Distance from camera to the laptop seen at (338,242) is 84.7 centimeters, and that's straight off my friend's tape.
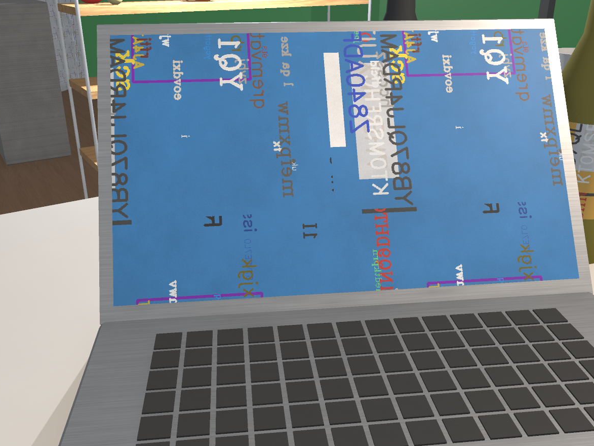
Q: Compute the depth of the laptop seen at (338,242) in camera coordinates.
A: 84.7 centimeters
